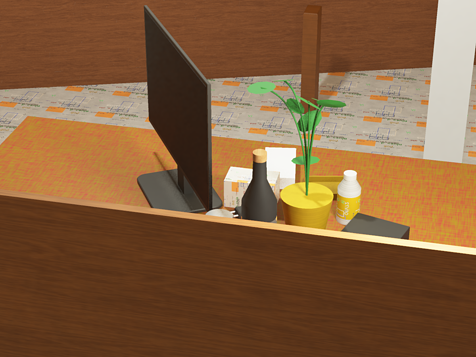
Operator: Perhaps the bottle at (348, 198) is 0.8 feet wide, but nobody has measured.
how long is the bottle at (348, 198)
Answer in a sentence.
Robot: I'd put the bottle at (348, 198) at 0.4 feet.
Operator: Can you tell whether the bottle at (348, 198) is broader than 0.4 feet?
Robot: No
